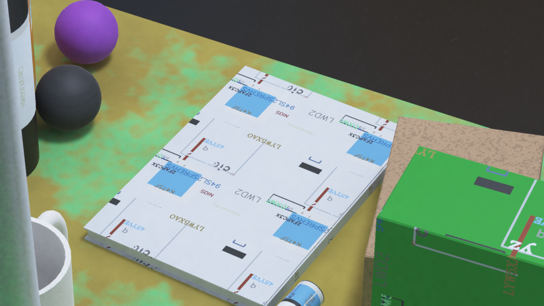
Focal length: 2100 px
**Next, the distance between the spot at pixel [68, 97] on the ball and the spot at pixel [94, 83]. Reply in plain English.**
~2 centimetres

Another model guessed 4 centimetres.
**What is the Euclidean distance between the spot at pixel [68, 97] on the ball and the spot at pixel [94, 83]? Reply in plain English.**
About 2 centimetres apart.

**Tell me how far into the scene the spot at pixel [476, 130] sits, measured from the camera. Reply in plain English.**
Roughly 128 centimetres.

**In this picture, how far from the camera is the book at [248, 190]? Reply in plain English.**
About 130 centimetres from the camera.

